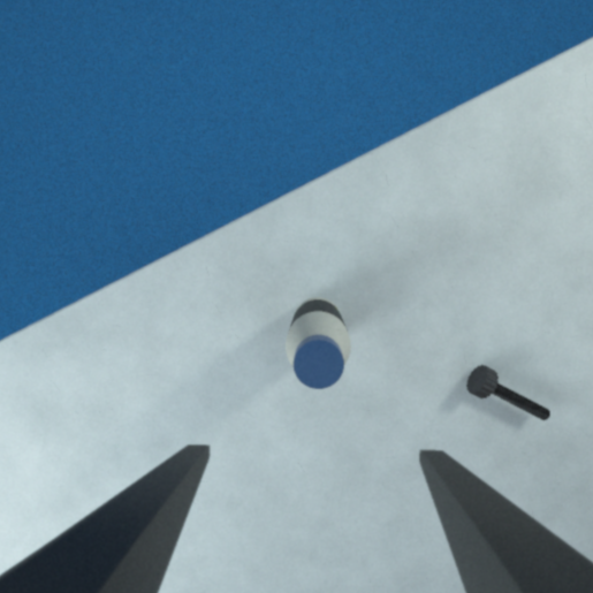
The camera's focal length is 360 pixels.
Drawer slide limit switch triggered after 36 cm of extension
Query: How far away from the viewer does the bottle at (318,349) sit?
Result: Approx. 20.9 cm
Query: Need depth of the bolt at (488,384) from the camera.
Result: Approx. 30.6 cm
